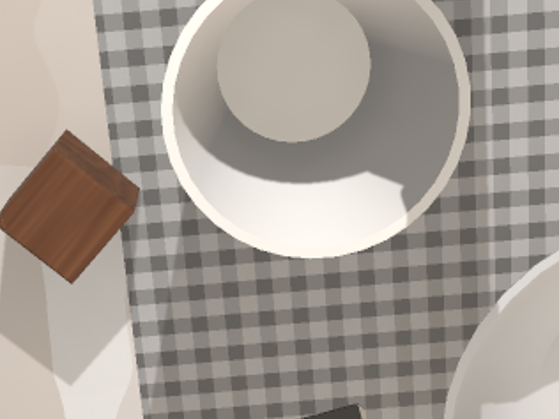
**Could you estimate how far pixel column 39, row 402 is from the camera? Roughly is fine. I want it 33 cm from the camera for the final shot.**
40 cm

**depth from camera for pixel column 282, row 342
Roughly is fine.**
40 cm

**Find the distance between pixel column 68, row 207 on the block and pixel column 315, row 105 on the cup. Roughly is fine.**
9 cm

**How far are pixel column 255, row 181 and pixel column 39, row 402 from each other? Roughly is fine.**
13 cm

